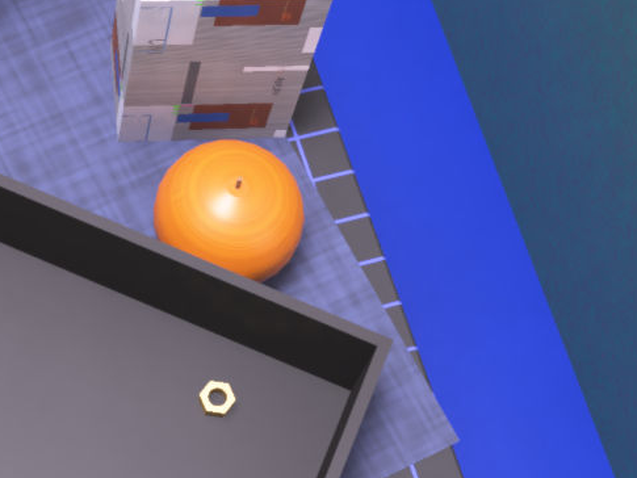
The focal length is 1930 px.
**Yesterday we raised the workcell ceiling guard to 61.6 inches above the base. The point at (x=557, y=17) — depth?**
Roughly 62.2 inches from the viewpoint.

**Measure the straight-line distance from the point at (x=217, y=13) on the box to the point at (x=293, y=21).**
They're about 1.6 inches apart.

